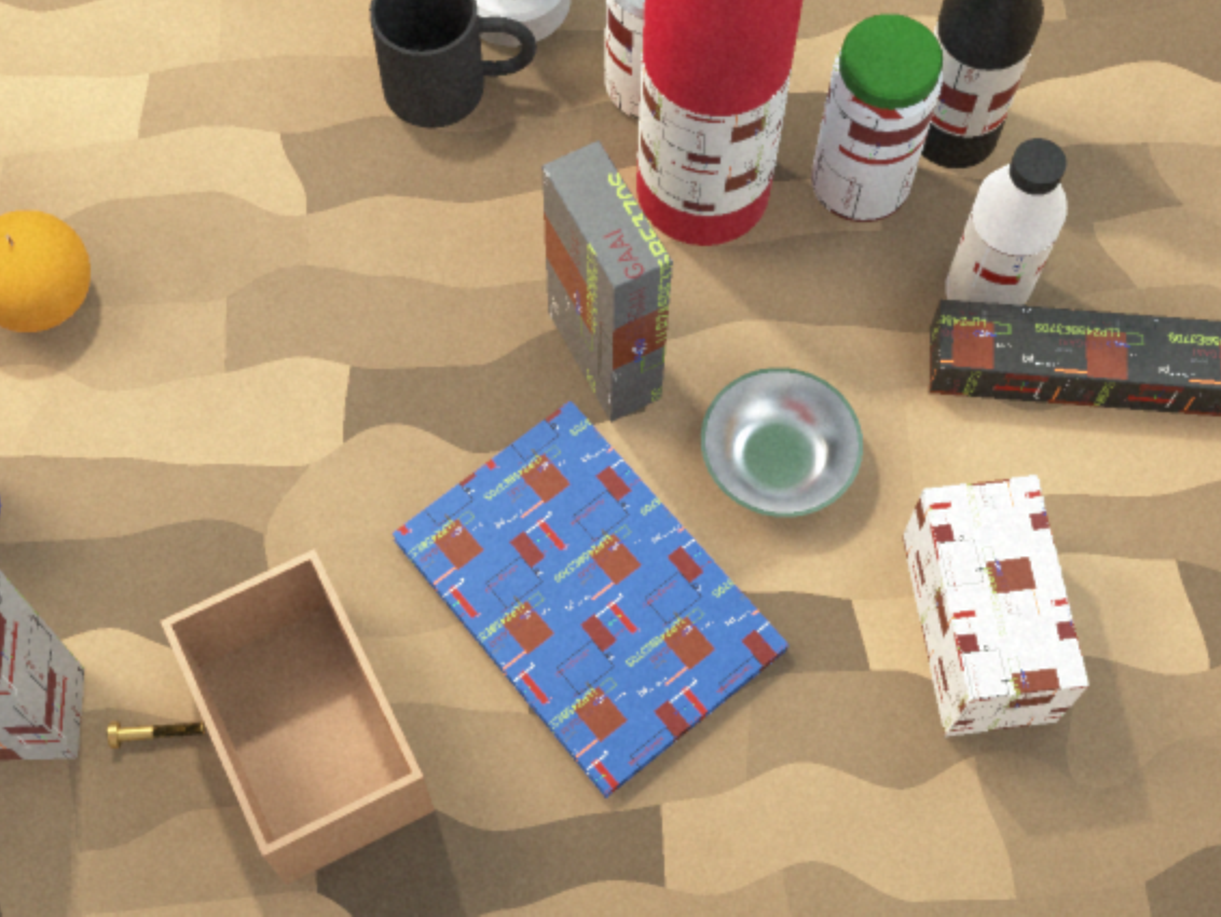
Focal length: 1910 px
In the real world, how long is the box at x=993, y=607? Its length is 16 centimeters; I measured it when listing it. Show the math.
Physical size ≈ 16.0 cm (your figure)
No estimate is needed, so the answer is 16.0 cm.
